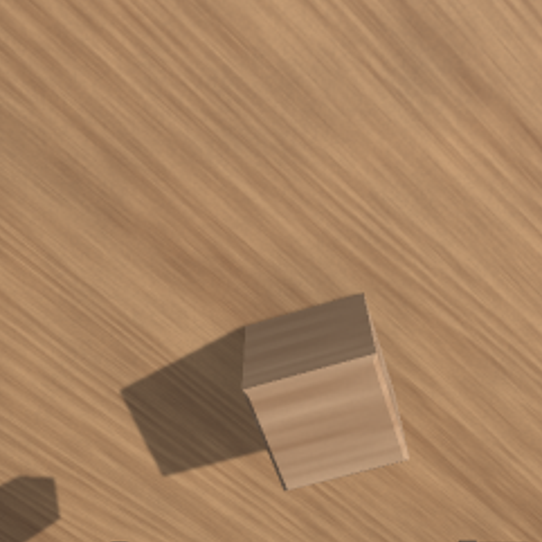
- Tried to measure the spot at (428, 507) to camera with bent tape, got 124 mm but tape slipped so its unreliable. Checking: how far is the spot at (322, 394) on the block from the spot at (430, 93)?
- Somewhere around 57 mm.
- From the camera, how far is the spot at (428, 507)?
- Close to 188 mm.
